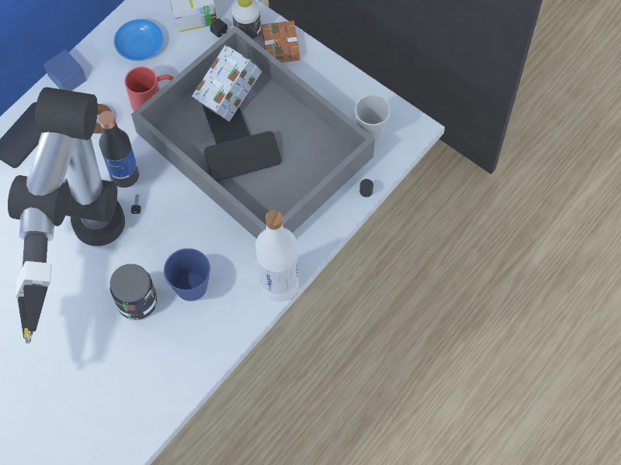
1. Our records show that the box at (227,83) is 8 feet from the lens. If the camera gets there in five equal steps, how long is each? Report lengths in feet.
1.6 feet
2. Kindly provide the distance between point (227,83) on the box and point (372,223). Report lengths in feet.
2.7 feet
